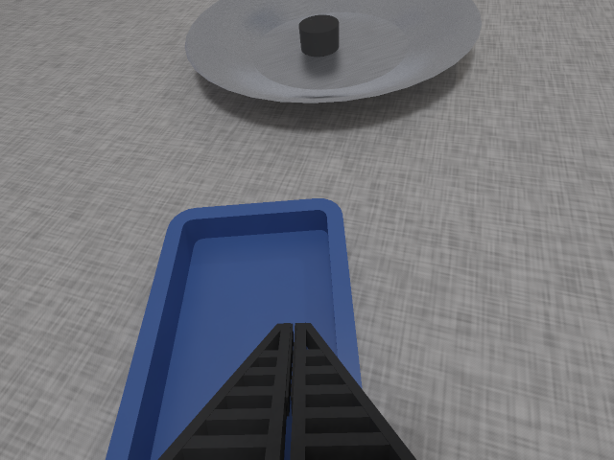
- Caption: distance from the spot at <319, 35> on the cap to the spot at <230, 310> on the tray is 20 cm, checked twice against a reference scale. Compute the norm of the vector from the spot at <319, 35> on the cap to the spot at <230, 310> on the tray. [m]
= 0.2
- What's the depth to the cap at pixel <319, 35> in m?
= 0.247
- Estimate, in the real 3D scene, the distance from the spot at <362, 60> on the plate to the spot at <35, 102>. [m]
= 0.242
